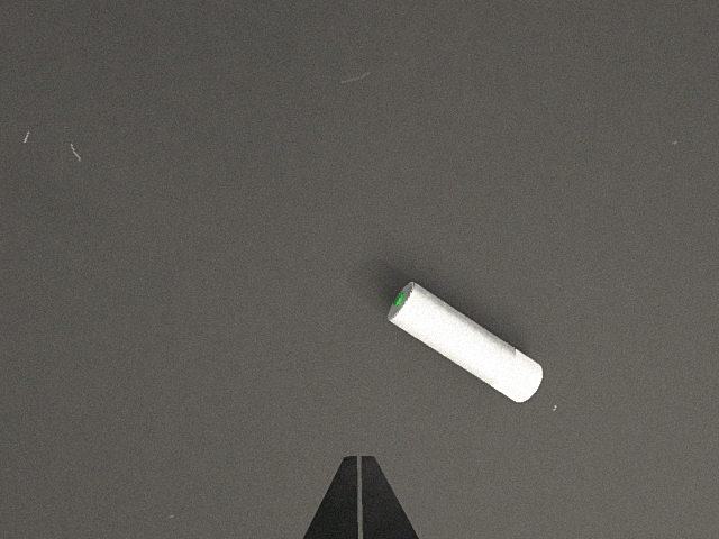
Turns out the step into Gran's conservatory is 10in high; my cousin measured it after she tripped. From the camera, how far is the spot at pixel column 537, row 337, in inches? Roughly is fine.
The camera is 9in from the spot at pixel column 537, row 337.
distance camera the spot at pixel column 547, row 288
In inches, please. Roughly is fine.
Close to 8in.
